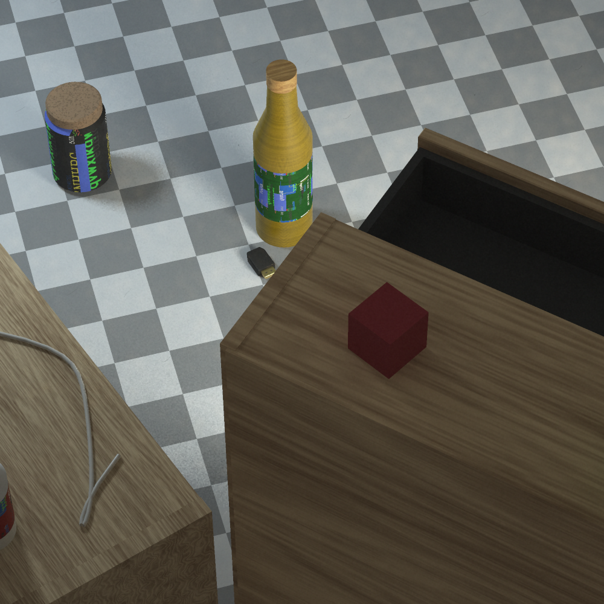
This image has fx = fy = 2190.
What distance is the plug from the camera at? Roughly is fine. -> 7 feet.
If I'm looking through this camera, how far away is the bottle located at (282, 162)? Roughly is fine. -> 7 feet.
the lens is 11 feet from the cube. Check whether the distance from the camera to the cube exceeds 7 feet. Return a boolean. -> True
